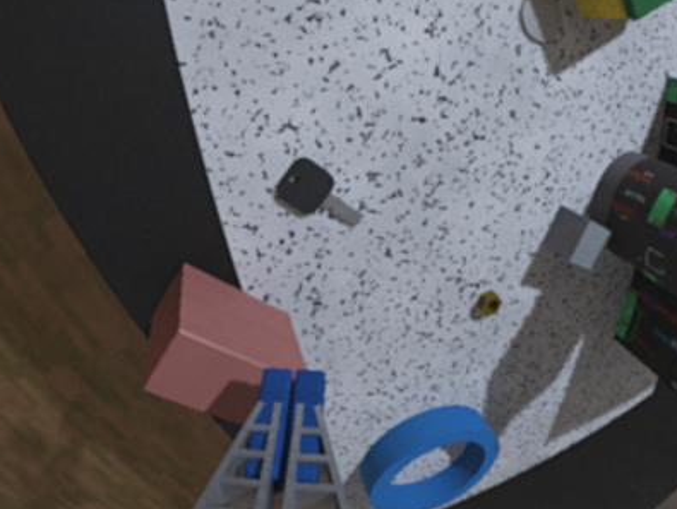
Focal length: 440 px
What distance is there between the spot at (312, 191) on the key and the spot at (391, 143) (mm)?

40 mm

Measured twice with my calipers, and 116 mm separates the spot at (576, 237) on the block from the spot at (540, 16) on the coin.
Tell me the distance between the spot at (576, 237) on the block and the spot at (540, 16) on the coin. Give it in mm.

116 mm

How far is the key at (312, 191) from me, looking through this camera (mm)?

183 mm

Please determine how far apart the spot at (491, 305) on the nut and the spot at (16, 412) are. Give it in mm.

1224 mm

